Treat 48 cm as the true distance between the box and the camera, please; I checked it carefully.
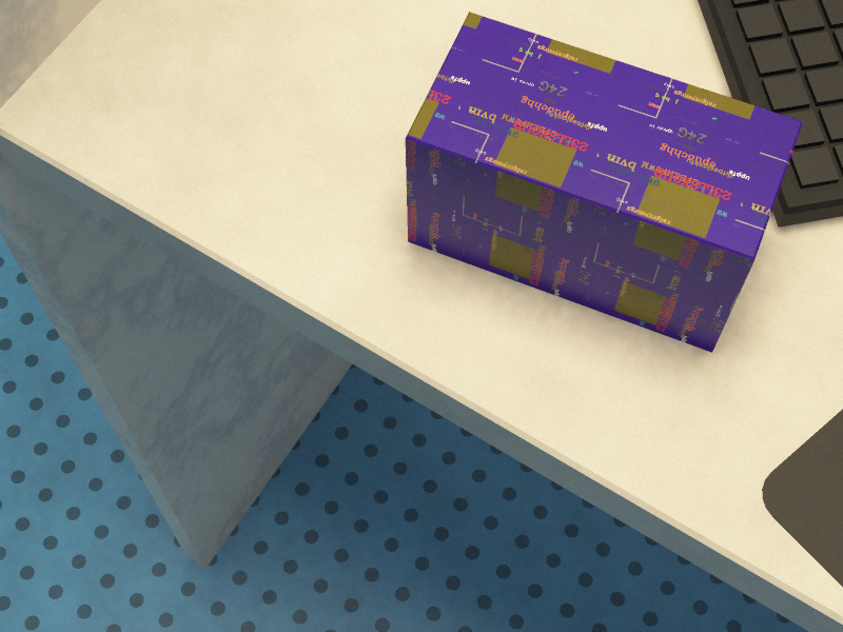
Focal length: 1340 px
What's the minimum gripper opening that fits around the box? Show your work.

Depth ≈ 48.0 cm (as stated)
Endpoints: (416, 117), (761, 238)
Apparent size = √((761 − 416)² + (238 − 117)²) = 366 px
Physical size = depth × apparent size ÷ focal length = 48.0 × 366 ÷ 1340 = 13.1 cm
